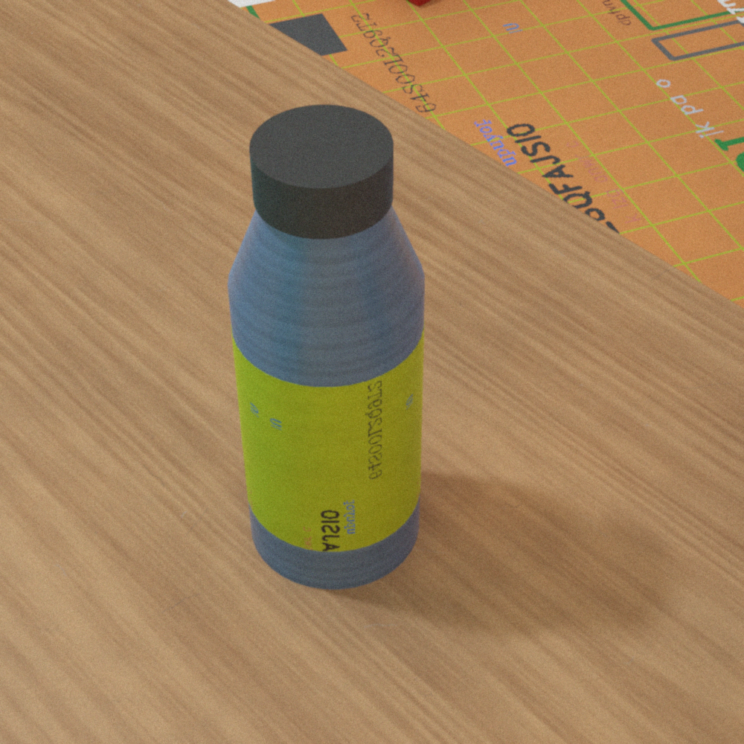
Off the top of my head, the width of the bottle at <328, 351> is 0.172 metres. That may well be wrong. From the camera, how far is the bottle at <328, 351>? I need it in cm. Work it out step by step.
Actual size ≈ 4.3 cm
Edge pixels: (233, 346), (423, 346)
Size in pixels = 423 - 233 = 190 px
Focal length ≈ 1490 px
Depth = focal length · actual size / size in pixels = 1490 · 4.3 / 190 = 33.7 cm
